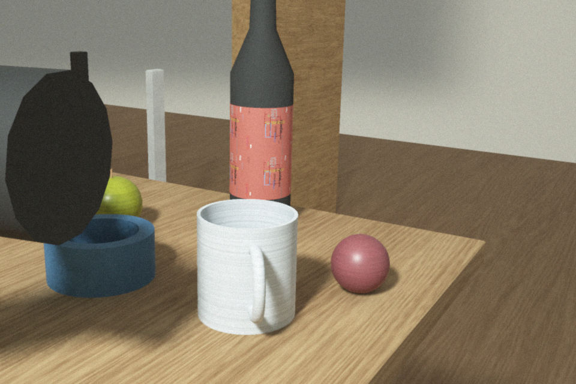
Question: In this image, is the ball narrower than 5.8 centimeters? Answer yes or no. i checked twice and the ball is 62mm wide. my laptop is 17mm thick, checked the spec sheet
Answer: No

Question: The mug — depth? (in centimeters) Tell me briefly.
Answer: 62.9 centimeters.

